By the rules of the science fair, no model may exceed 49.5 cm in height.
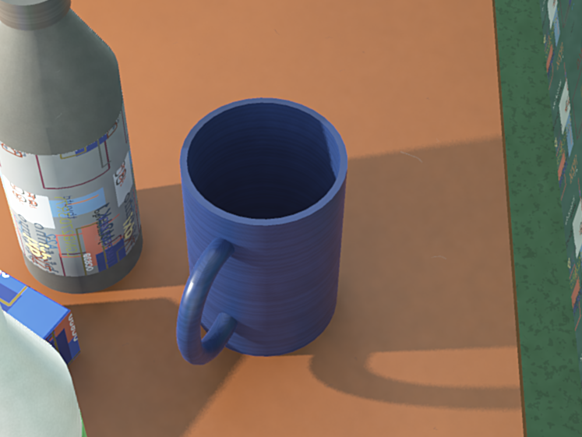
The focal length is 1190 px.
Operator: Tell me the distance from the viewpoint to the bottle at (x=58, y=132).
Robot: ~48.2 cm.
